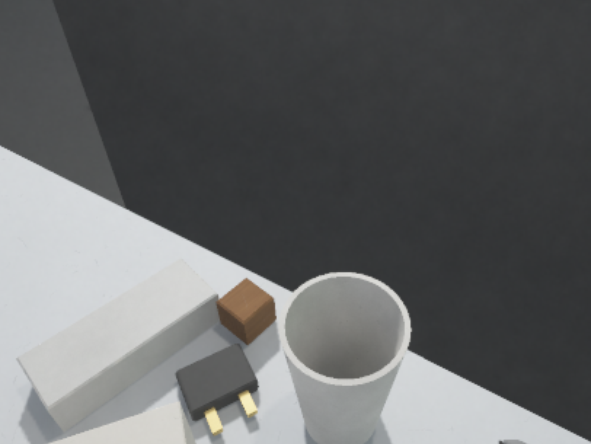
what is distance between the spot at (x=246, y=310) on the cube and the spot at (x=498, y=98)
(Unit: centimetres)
Roughly 32.6 cm

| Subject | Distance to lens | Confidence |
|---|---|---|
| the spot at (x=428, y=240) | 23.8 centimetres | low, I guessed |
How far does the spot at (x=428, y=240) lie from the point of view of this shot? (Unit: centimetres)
Roughly 67.1 cm

